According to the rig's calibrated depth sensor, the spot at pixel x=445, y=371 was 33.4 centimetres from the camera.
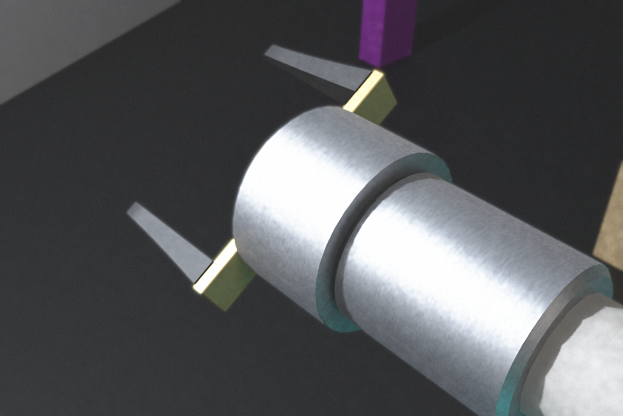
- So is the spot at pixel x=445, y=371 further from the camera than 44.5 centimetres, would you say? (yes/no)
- No.
